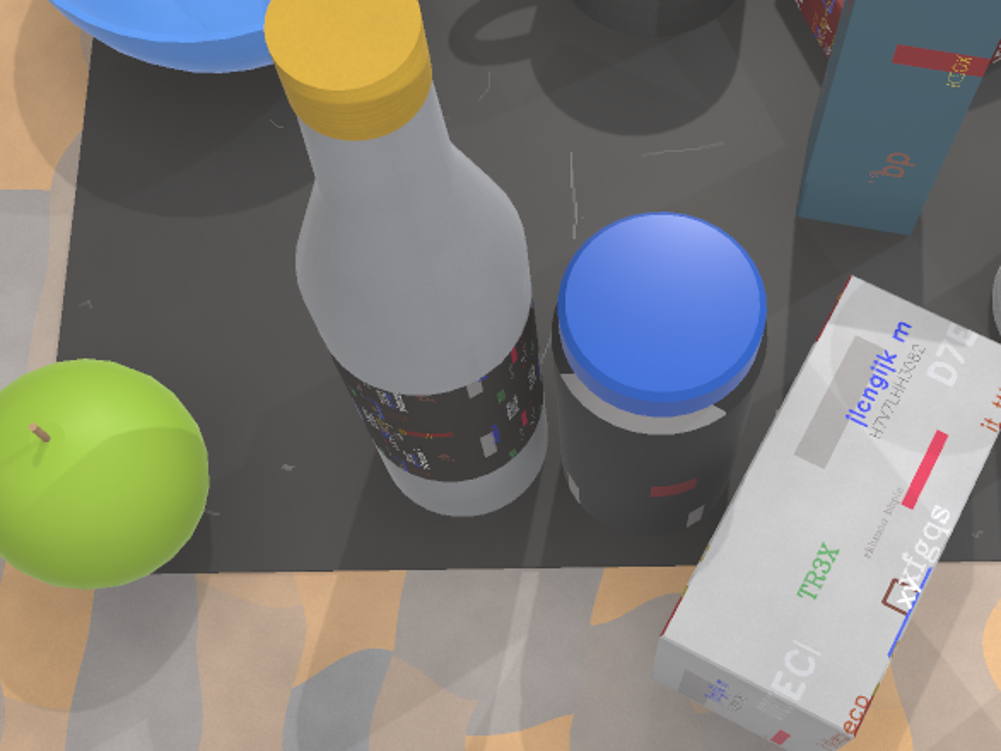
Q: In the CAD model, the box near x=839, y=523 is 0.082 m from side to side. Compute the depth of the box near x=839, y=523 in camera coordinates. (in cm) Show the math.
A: Actual size ~ 8.2 cm (from the question)
Edge pixels: (743, 476), (933, 566)
Size in pixels = sqrt((933 - 743)**2 + (566 - 476)**2) = 210 px
Focal length ~ 1310 px
Distance from the camera = focal length * actual size / size in pixels = 1310 * 8.2 / 210 = 51.2 cm
